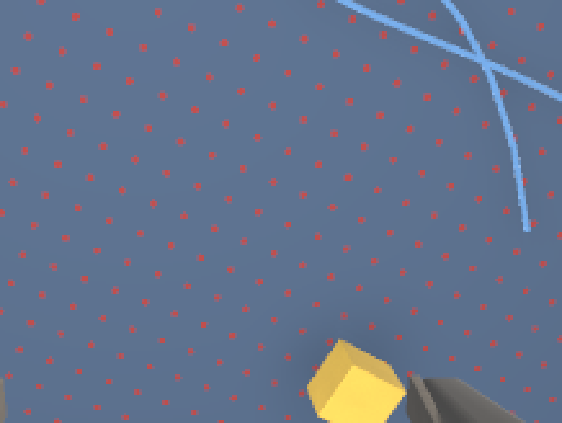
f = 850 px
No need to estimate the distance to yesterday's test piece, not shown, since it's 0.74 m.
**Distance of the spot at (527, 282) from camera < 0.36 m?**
Nope.

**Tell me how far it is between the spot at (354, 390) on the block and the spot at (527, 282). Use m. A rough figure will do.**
0.11

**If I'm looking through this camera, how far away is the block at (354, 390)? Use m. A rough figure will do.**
0.43

